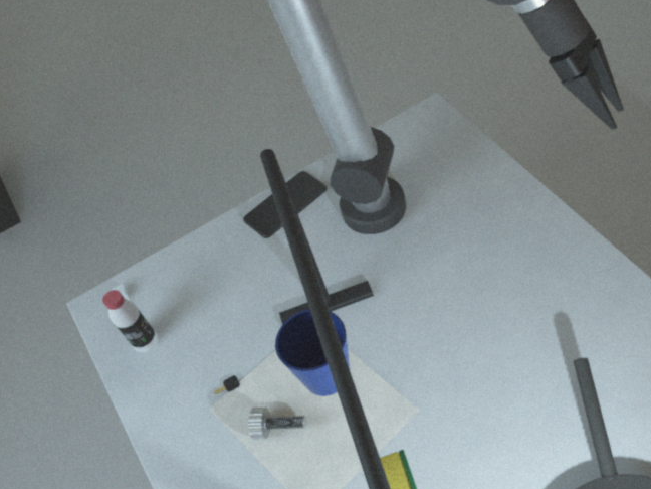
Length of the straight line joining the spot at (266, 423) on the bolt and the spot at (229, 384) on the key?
approximately 119 millimeters
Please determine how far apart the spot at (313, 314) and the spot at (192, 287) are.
approximately 598 millimeters
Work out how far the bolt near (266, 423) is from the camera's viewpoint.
approximately 1188 millimeters
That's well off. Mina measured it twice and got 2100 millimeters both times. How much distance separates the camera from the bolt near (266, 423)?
2100 millimeters
